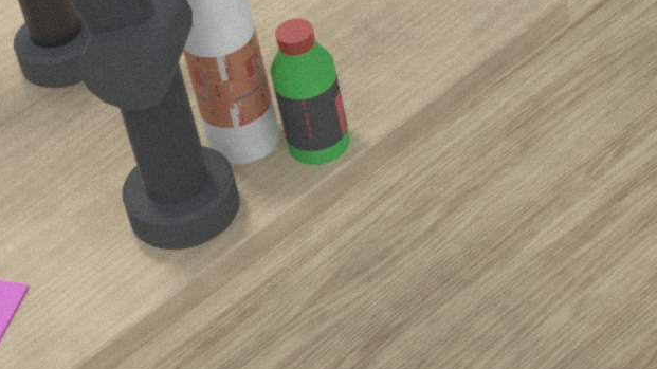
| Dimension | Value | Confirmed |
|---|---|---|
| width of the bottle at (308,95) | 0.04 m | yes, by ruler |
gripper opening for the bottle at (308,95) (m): 0.04
